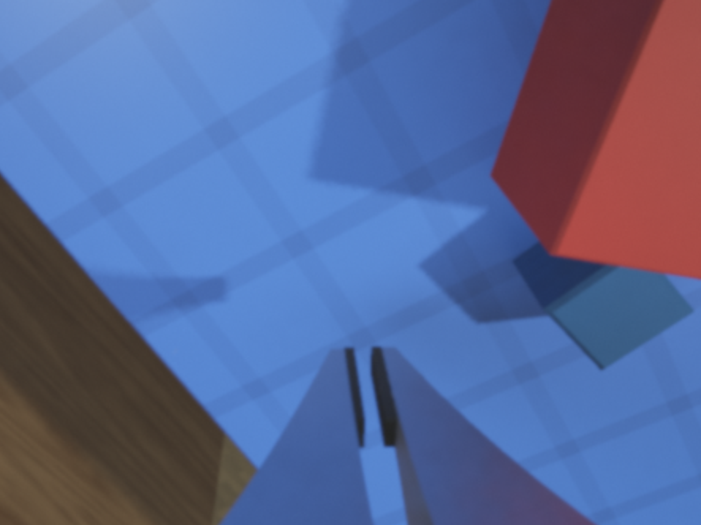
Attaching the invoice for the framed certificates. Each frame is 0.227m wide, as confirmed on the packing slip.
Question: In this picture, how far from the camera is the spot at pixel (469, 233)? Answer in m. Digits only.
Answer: 0.173

